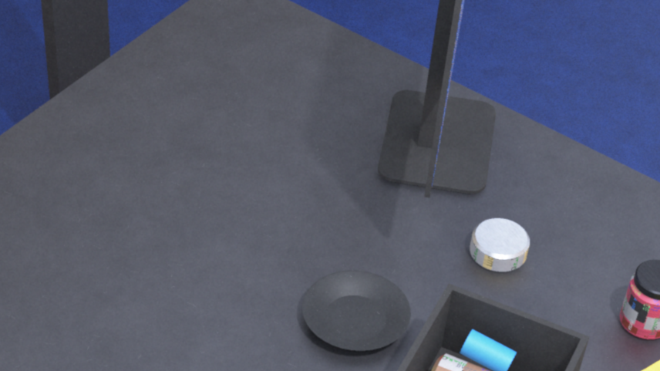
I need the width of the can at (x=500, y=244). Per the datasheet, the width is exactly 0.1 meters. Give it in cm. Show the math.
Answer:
True size ≈ 10.0 cm (given)
Answer: 10.0 cm
